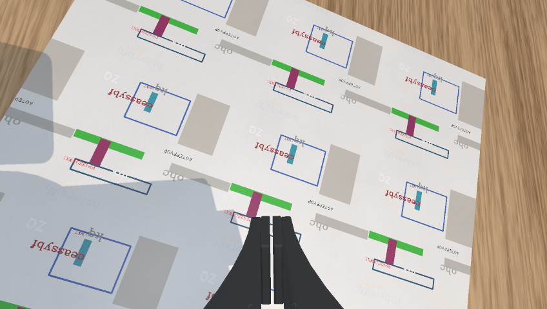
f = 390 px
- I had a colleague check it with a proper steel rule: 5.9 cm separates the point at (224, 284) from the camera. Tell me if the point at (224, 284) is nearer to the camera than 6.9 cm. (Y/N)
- Y
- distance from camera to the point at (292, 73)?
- about 15.5 cm
